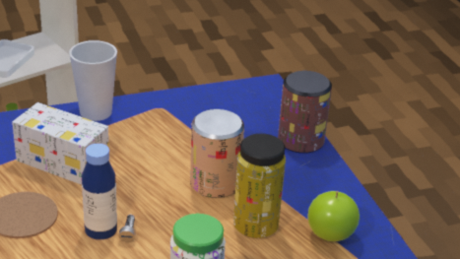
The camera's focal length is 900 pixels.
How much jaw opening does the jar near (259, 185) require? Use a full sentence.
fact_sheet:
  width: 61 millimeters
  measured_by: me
The width across the jar near (259, 185) works out to 61 millimeters.
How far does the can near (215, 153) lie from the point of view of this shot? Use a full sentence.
The camera sees the can near (215, 153) at a depth of 1258 millimeters.
